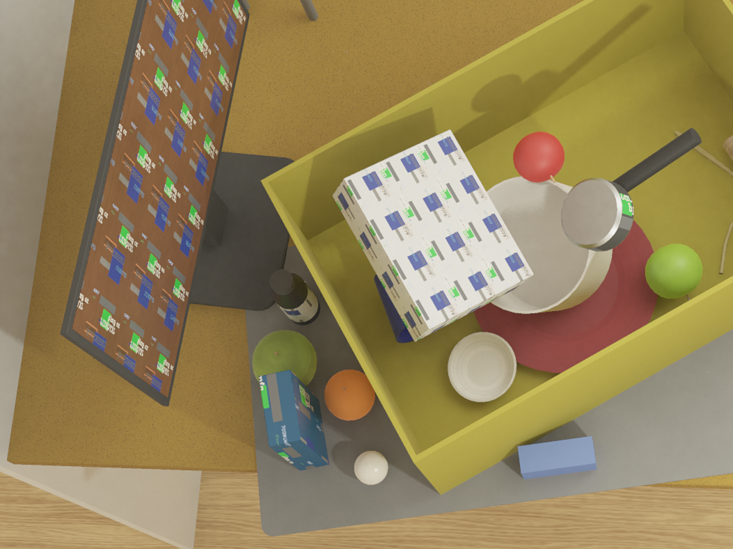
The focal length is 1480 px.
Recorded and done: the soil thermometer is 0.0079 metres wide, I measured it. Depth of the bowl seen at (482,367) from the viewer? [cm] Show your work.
True size ≈ 8.8 cm
Edge pixels: (449, 377), (514, 356)
Apparent size = √((514 - 449)² + (377 - 356)²) = 68 px
Depth = focal length × true size / apparent size = 1480 × 8.8 / 68 = 191.5 cm
